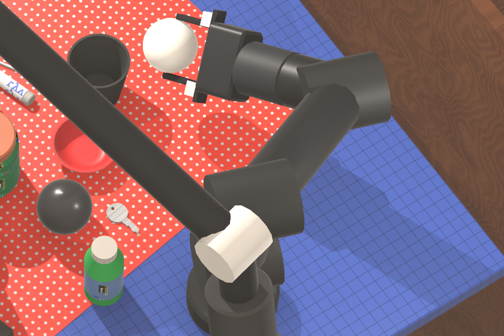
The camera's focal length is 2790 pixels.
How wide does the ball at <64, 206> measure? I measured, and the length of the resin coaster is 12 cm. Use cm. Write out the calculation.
Depth ≈ 329.5 cm
Opposite edges: (36, 206), (92, 206)
Size in pixels = 92 - 36 = 56 px
Physical size = depth * size in pixels / focal length = 329.5 * 56 / 2790 = 6.6 cm
